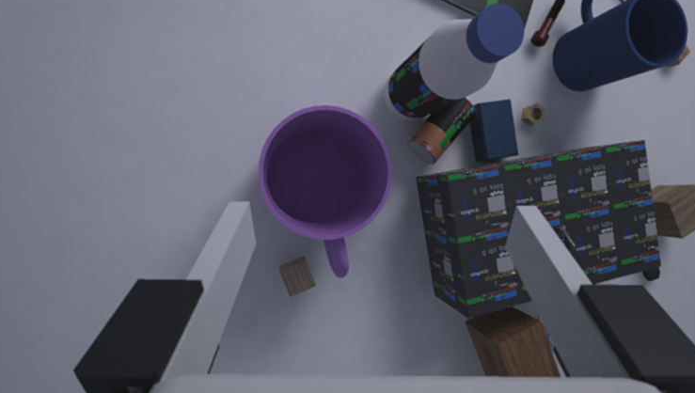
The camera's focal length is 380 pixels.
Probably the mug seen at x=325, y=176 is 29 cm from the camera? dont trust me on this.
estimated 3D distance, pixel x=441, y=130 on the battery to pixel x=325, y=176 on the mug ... 11.2 cm
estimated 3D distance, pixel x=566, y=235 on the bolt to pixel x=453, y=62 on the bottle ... 18.5 cm
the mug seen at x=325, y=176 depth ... 34.6 cm
